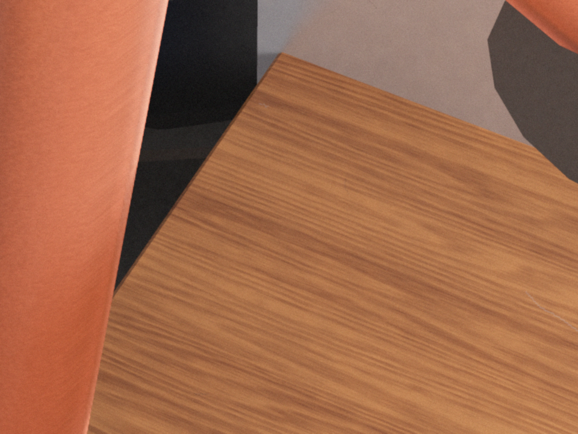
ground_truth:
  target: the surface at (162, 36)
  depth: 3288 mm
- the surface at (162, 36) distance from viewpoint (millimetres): 3288
